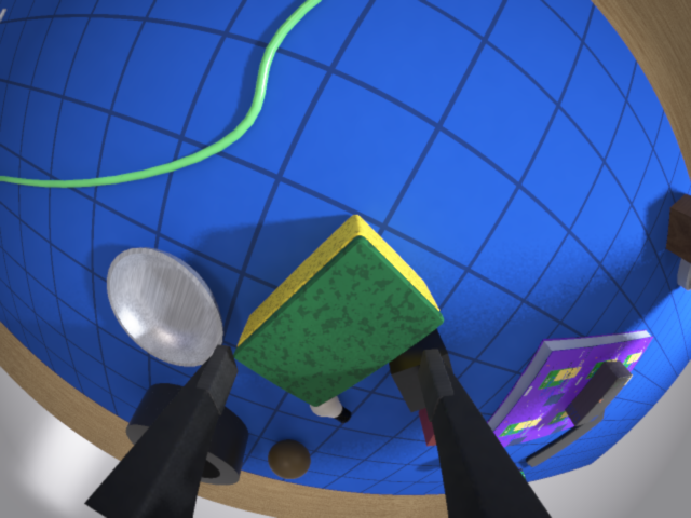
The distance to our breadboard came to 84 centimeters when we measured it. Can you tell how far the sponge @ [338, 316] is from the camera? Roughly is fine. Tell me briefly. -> Approximately 12 centimeters.
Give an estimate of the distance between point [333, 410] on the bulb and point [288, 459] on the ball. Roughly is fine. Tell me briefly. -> 8 centimeters or so.
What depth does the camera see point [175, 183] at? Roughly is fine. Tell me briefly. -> I'd say 13 centimeters.
